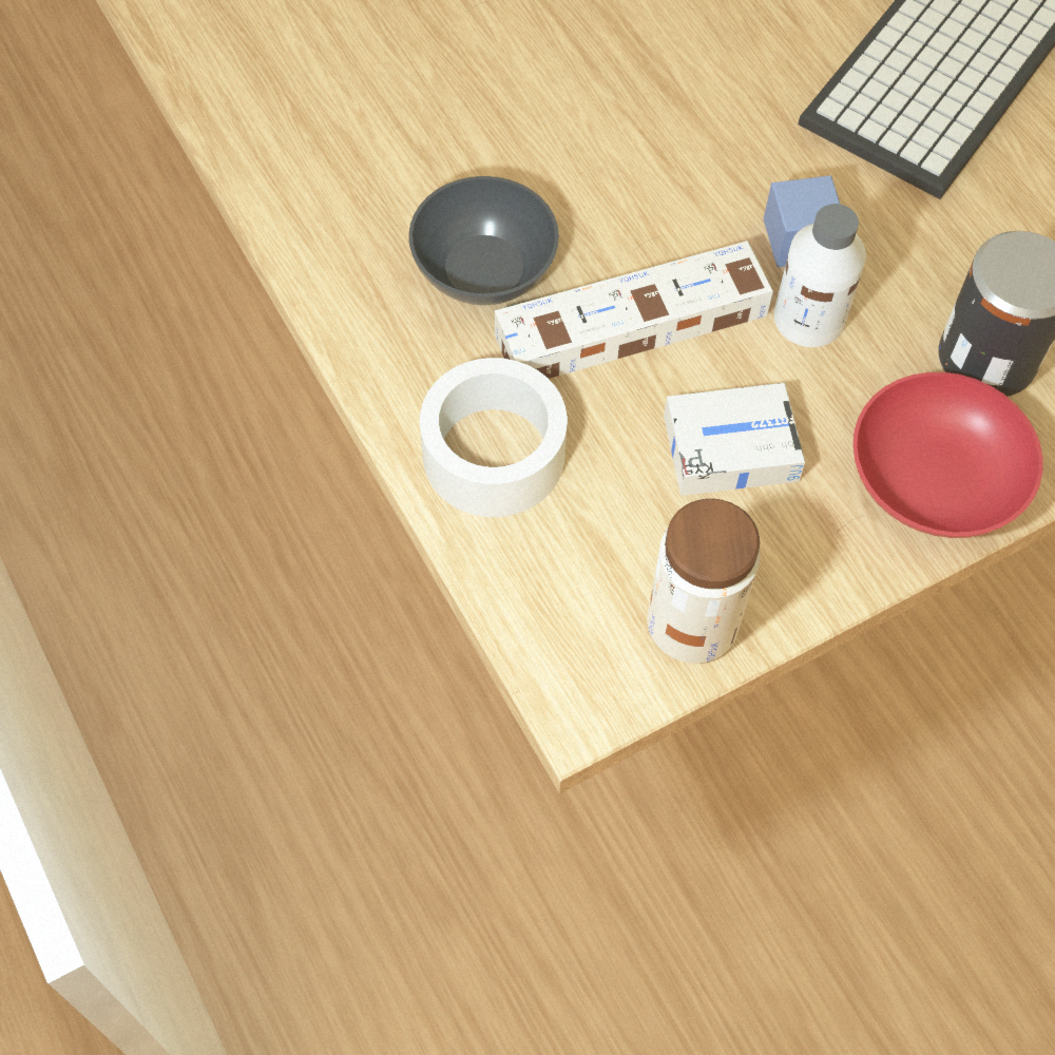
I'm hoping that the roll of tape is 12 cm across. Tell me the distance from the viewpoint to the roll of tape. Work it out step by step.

Real size ≈ 9.9 cm
Edge pixels: (421, 437), (566, 437)
Apparent size = 566 - 421 = 145 px
Focal length ≈ 1660 px
Distance from the camera = focal length * real size / apparent size = 1660 * 9.9 / 145 = 113.3 cm
